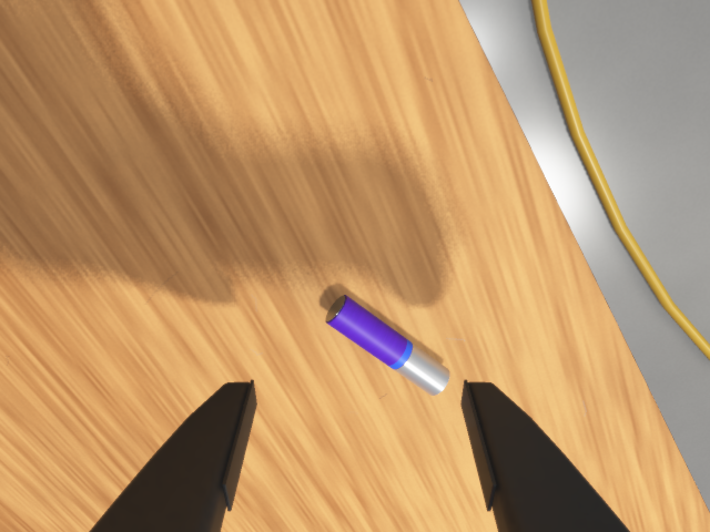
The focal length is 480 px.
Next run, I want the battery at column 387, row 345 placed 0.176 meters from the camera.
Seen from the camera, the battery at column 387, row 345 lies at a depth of 0.148 meters.
